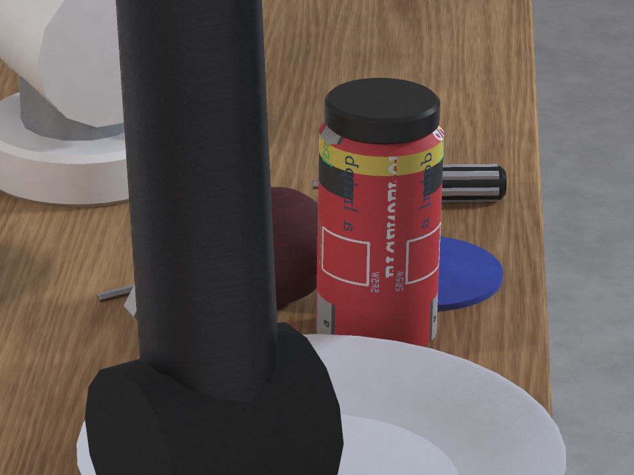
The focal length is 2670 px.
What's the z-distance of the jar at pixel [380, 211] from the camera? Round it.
Around 1.42 m.
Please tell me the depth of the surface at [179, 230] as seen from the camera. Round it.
Around 0.93 m.
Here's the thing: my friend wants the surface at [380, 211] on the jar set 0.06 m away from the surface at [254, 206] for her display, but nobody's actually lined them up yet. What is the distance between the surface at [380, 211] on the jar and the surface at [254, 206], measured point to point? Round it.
Around 0.48 m.
